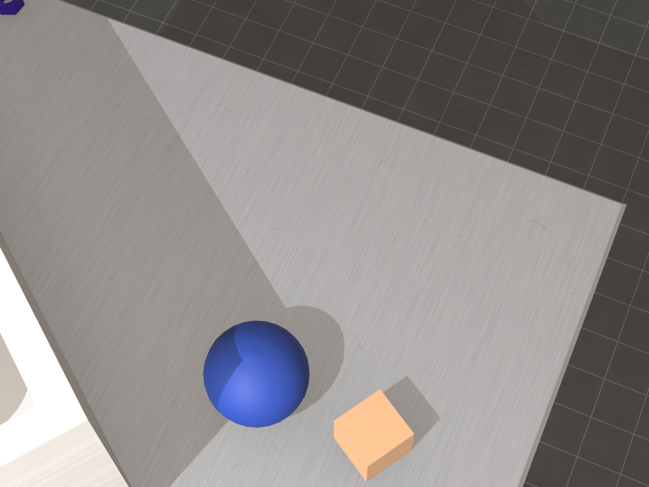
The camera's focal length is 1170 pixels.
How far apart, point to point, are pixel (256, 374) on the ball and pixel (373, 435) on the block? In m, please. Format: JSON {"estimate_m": 0.052}
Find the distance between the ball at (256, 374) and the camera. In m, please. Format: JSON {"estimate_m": 0.45}
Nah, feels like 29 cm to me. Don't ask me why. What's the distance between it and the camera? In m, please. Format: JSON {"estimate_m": 0.45}
